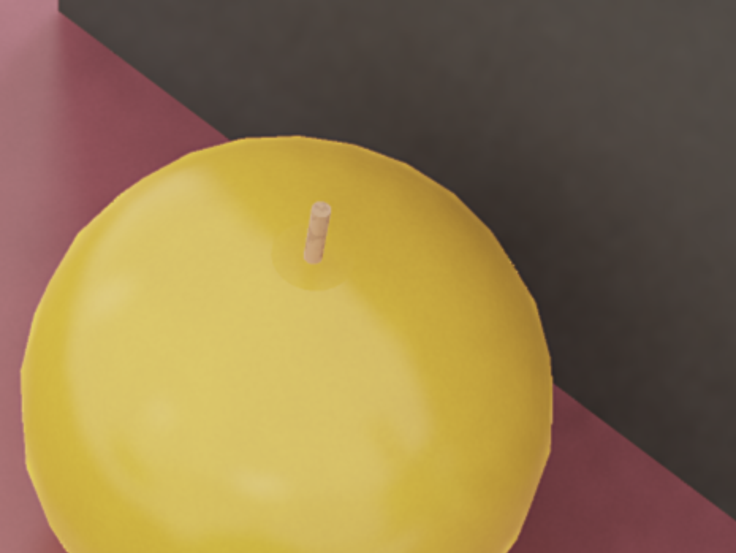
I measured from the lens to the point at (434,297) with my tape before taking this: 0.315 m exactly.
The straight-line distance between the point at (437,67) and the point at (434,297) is 0.074 m.
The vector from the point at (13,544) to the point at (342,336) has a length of 0.104 m.
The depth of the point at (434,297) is 0.315 m.
